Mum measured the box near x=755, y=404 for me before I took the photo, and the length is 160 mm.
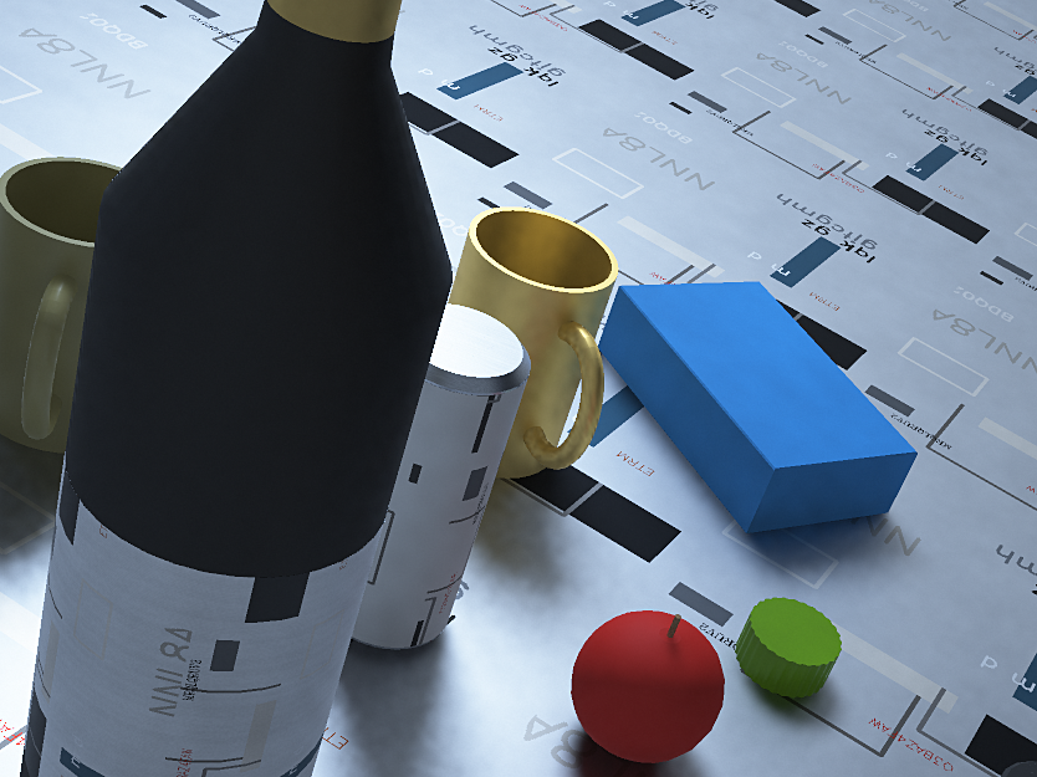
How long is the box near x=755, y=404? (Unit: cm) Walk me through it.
Physical span ≈ 16.0 cm (from the question)
No estimate is needed, so the answer is 16.0 cm.
